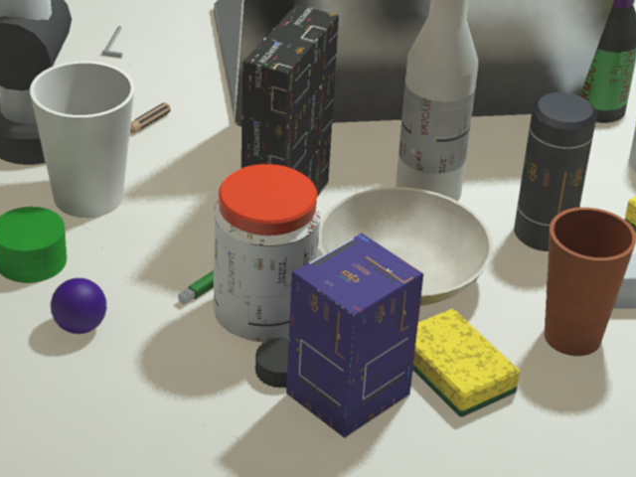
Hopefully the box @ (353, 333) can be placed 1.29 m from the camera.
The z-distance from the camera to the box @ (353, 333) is 1.1 m.
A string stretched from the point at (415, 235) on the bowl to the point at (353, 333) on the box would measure 0.26 m.
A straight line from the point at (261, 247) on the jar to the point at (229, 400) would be 0.12 m long.
